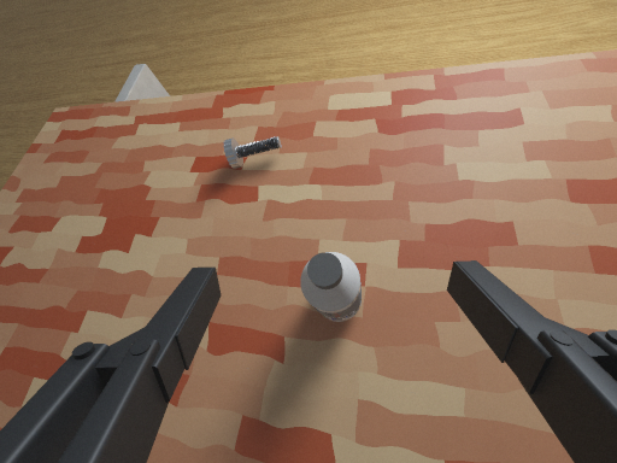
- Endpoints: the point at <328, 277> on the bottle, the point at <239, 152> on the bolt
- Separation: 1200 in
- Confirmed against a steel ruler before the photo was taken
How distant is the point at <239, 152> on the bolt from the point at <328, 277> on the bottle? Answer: That 1200 in doesn't fit this picture. I'd estimate 11.9 in.
